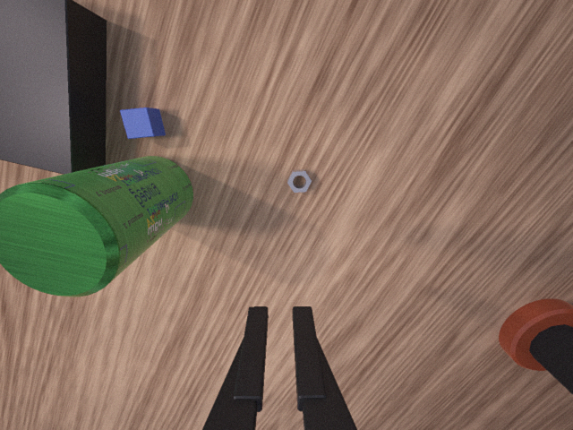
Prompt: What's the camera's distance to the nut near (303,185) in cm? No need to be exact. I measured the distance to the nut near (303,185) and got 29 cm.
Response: 29 cm

